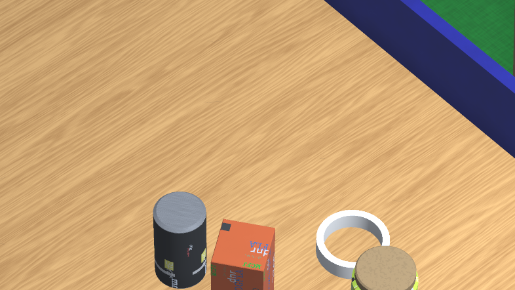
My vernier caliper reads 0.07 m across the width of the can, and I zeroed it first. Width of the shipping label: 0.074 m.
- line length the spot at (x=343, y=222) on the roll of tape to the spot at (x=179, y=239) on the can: 0.27 m.
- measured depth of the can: 3.67 m.
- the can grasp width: 0.07 m.
